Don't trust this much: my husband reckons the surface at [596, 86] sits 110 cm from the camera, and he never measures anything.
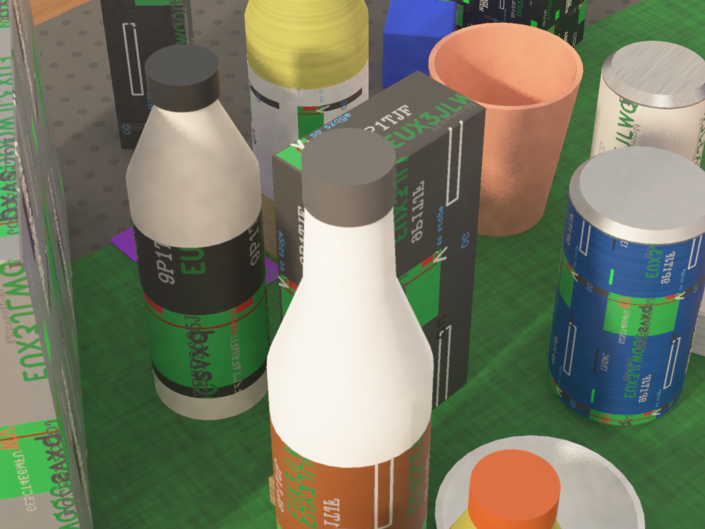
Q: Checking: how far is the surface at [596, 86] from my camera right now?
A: Approx. 87.5 cm.
